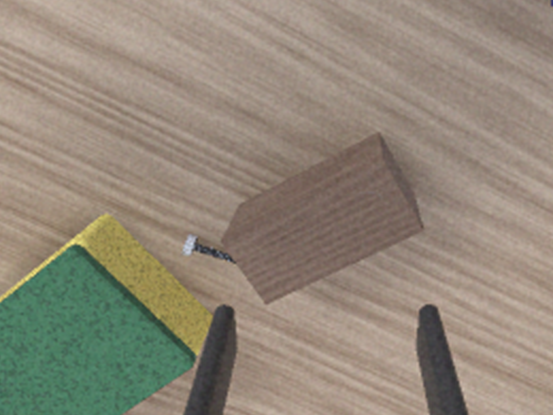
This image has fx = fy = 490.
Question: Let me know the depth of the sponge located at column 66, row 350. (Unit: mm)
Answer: Roughly 232 millimeters.

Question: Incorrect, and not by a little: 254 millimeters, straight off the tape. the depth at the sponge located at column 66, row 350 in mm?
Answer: 254 millimeters.

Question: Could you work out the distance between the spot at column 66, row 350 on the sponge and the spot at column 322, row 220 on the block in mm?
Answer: Roughly 136 millimeters.

